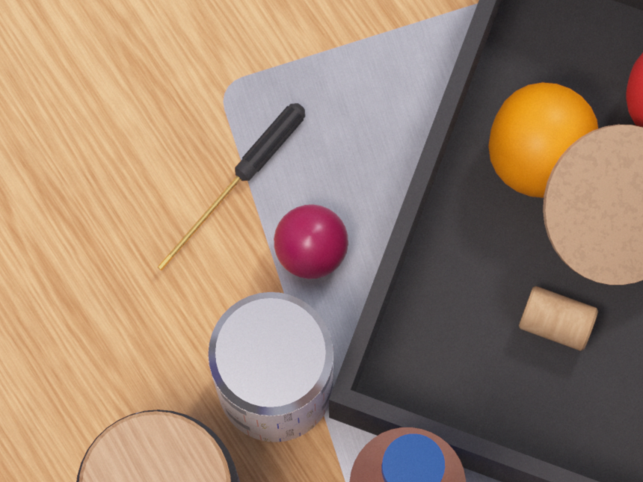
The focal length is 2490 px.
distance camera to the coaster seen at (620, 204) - 55.2 inches
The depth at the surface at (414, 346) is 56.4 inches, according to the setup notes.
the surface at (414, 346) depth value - 56.4 inches
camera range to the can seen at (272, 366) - 51.6 inches
